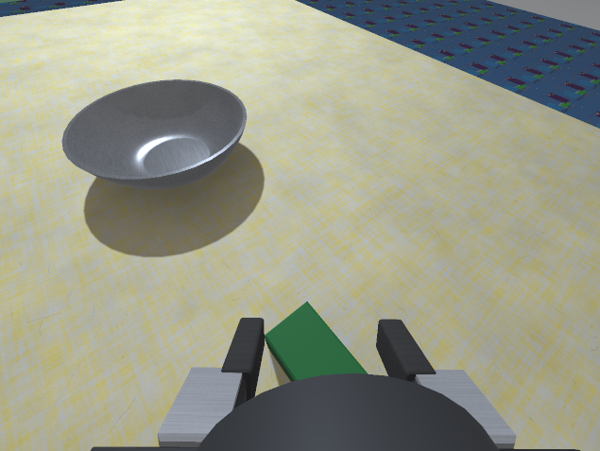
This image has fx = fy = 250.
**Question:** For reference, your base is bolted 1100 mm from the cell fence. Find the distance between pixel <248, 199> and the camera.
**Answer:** approx. 234 mm

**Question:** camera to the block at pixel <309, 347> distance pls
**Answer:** approx. 130 mm

